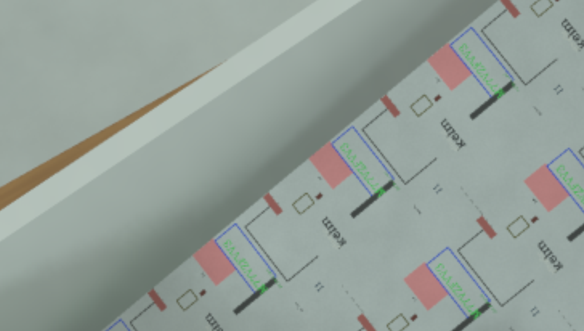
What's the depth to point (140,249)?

around 39.8 inches

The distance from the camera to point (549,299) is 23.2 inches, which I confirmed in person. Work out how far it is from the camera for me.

23.2 inches

